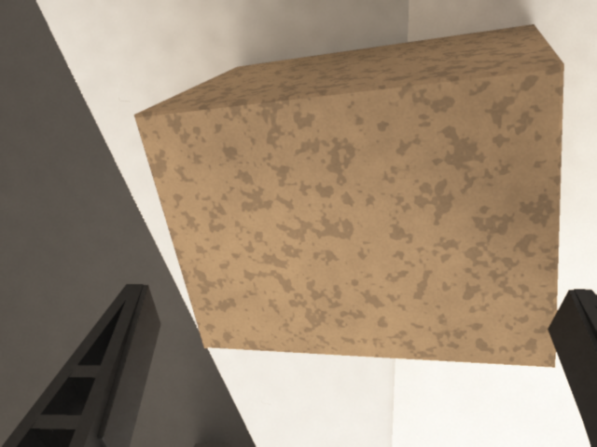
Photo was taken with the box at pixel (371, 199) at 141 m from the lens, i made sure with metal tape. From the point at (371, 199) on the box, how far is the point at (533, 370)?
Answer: 150 mm.
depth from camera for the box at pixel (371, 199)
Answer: It looks closer to 141 mm, so I'd double-check that 141 m.
